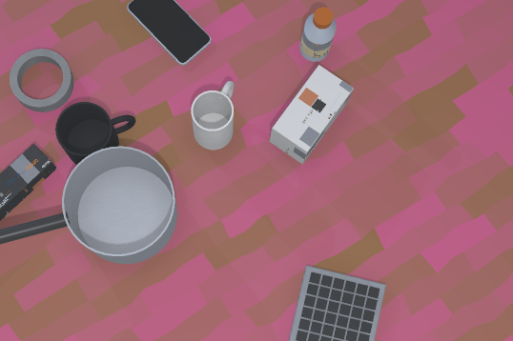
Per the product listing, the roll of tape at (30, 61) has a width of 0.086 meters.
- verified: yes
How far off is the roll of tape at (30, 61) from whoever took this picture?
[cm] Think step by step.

Real span = 8.6 cm (as stated)
Endpoints: (14, 93), (69, 66)
Span in pixels = sqrt((69 - 14)^2 + (93 - 66)^2) = 61 px
Focal length: about 710 px
Depth = focal length * real span / span in pixels = 710 * 8.6 / 61 = 100.1 cm
